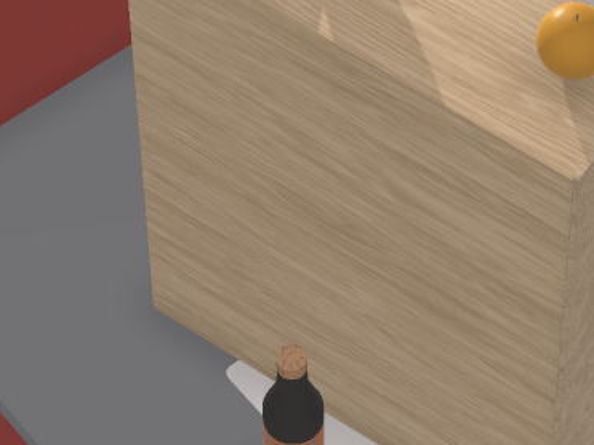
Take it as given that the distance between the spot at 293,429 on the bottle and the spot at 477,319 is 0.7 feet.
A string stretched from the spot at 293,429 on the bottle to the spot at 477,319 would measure 0.7 feet.
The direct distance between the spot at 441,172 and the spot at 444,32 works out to 0.3 feet.
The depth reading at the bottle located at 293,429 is 10.2 feet.
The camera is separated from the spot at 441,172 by 9.3 feet.
